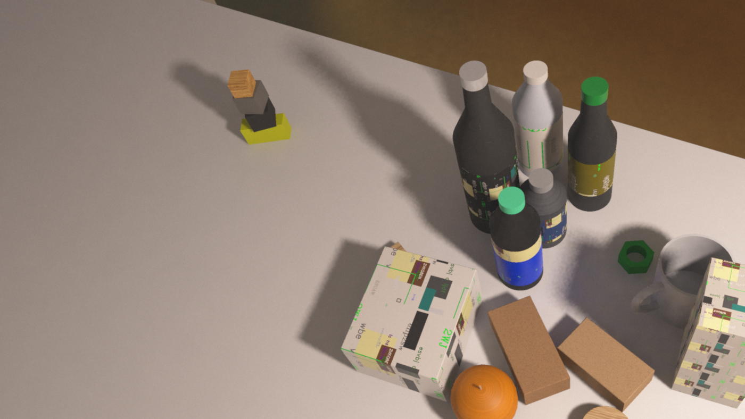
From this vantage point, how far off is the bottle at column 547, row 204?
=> 88.5 cm
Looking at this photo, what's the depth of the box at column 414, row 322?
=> 85.7 cm
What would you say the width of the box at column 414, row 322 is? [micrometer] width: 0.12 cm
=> That 0.12 cm doesn't fit this picture. I'd estimate 14.7 cm.
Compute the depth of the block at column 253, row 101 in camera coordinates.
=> 109.1 cm
